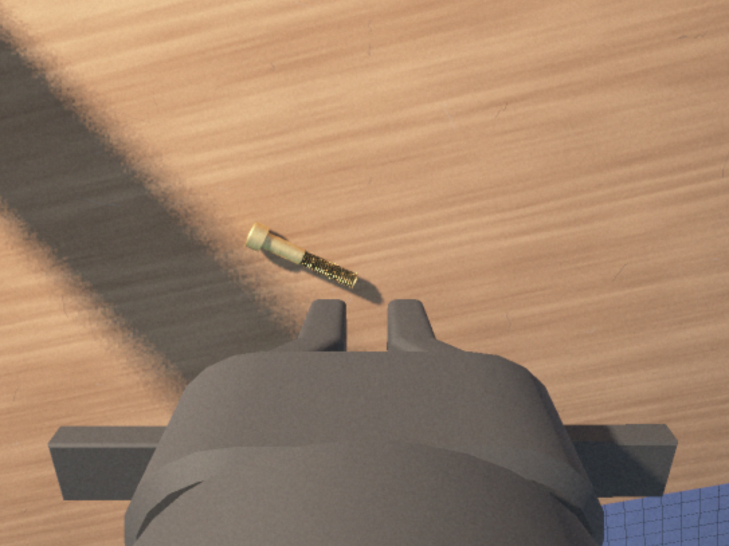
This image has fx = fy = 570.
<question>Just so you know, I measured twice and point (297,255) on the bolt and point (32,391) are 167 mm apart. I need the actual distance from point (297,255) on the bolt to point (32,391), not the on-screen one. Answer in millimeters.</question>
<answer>167 mm</answer>
